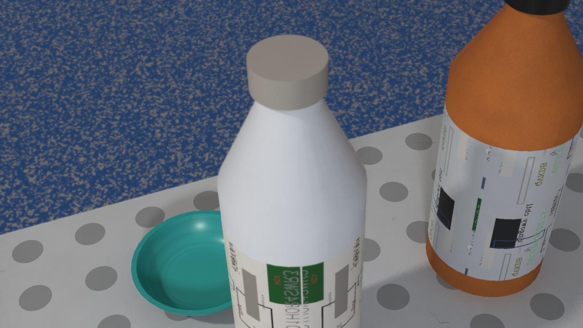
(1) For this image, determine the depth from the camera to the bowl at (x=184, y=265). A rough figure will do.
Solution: 0.47 m
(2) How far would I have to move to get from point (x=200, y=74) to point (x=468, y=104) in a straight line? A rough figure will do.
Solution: 1.77 m
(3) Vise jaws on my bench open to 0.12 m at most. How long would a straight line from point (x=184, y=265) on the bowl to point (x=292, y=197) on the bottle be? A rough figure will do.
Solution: 0.19 m
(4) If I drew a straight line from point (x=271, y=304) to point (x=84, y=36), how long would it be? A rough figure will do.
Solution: 2.06 m
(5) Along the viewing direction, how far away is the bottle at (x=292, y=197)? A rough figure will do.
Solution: 0.3 m
